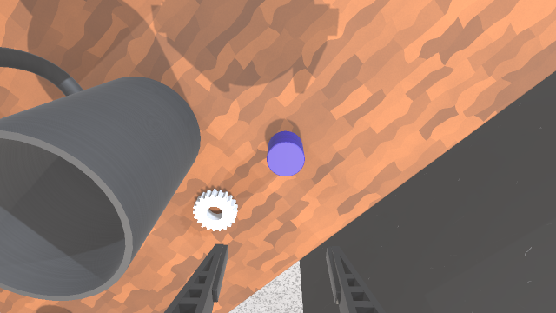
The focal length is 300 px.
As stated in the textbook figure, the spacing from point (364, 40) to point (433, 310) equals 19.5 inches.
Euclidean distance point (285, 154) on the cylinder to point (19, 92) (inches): 7.8
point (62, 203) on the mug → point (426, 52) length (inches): 10
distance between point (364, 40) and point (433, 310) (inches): 19.5
